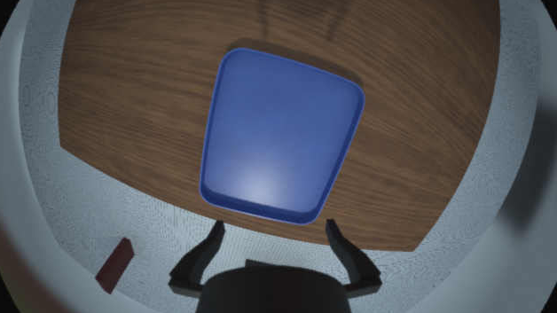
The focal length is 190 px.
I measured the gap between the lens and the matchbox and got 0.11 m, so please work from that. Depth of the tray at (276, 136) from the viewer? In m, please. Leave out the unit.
0.333

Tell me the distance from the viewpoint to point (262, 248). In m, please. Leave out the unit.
1.534

